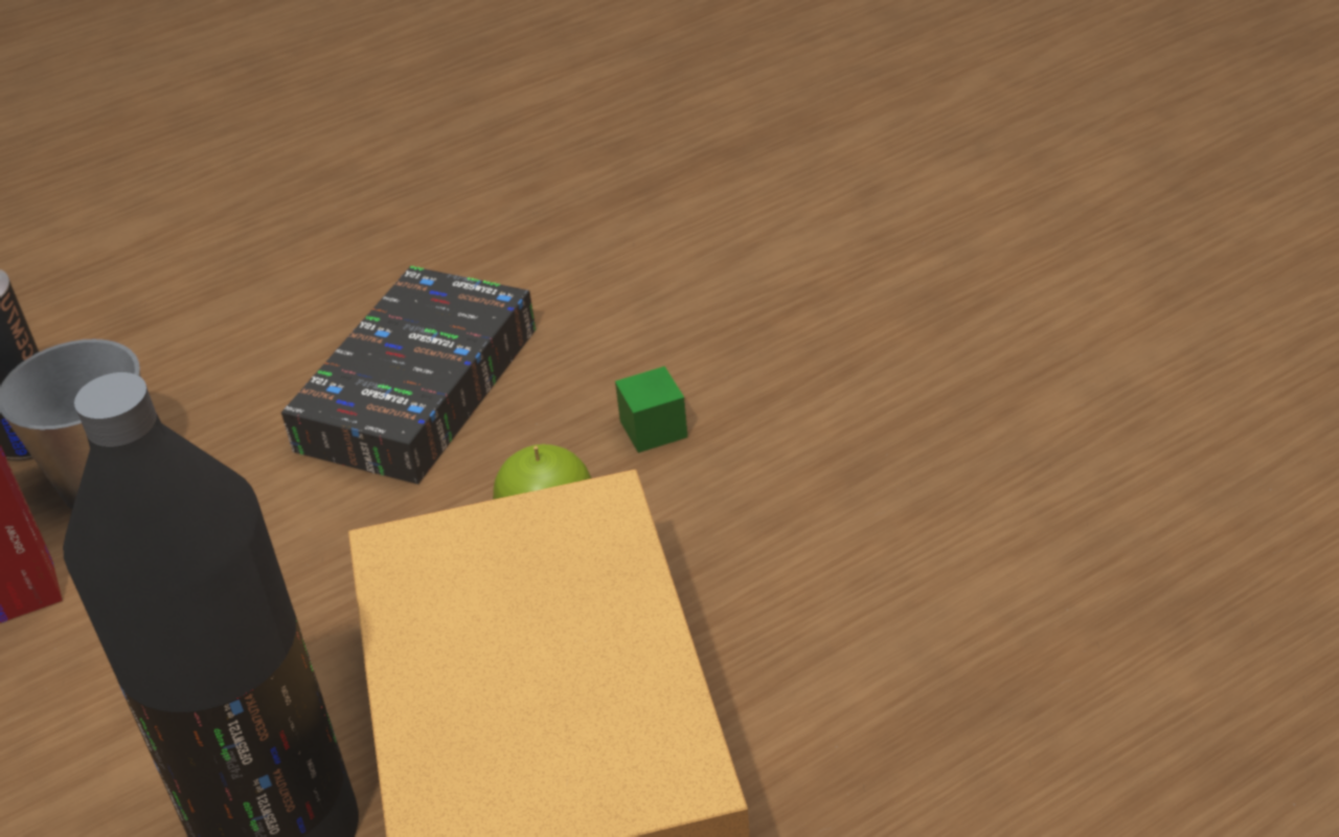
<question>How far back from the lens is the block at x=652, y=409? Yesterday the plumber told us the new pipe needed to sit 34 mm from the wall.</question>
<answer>1095 mm</answer>
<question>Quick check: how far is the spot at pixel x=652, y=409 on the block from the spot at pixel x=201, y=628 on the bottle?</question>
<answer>417 mm</answer>
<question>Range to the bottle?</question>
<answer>741 mm</answer>
